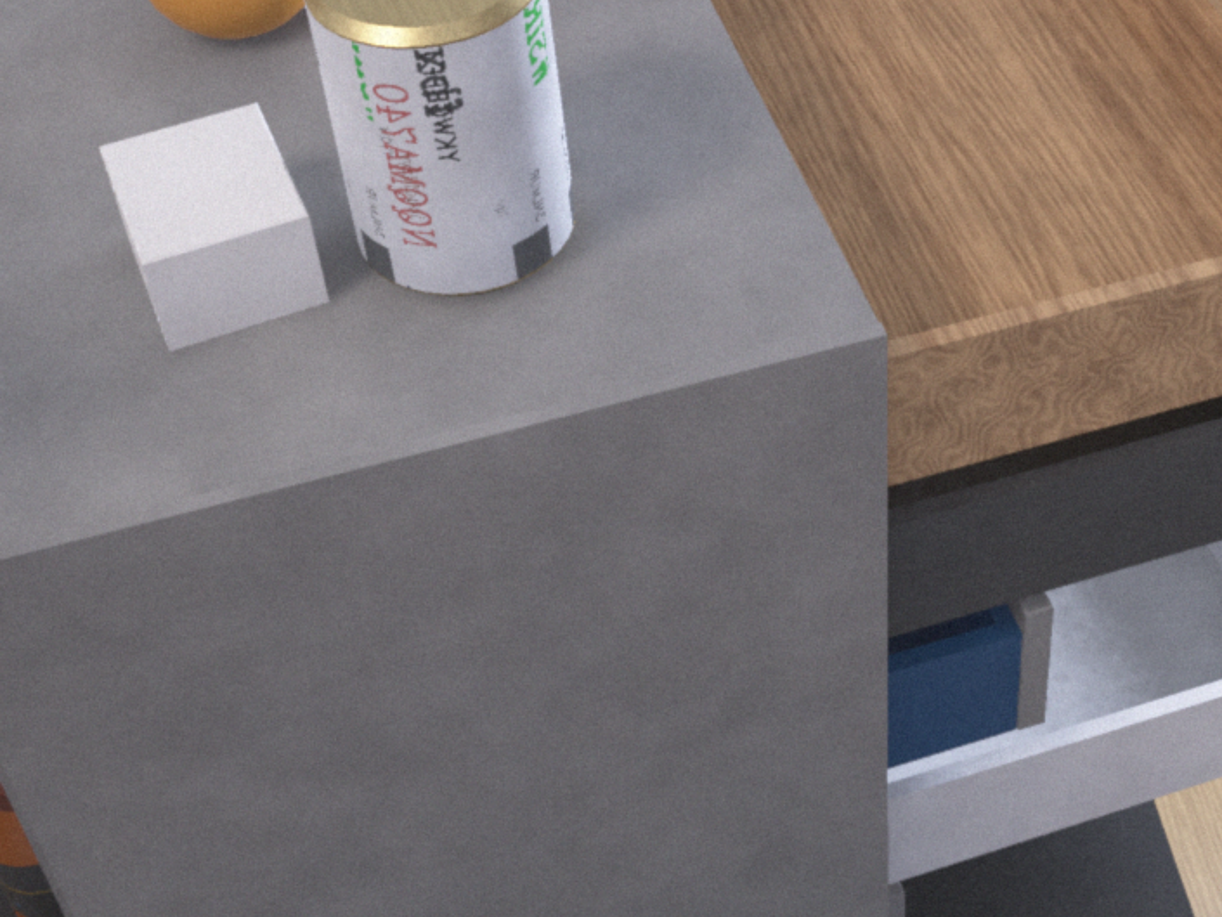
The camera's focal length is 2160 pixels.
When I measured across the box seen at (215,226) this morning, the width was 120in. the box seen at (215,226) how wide That 120in doesn't fit this picture. I'd estimate 2.1in.
